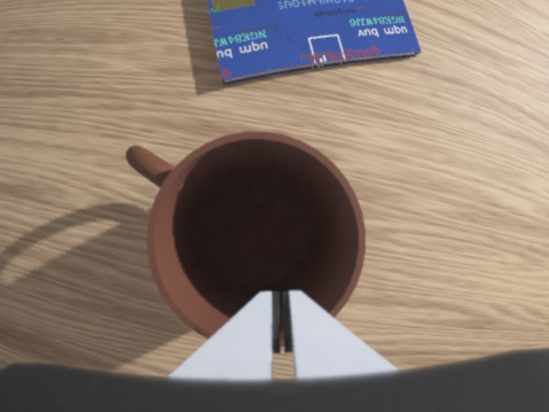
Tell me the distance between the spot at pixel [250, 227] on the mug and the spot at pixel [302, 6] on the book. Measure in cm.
about 16.9 centimeters
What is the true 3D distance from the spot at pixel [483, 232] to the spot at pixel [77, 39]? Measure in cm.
about 36.9 centimeters
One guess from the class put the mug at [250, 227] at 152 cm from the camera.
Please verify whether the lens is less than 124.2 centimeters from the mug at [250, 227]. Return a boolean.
true
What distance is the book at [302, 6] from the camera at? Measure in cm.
about 24.1 centimeters
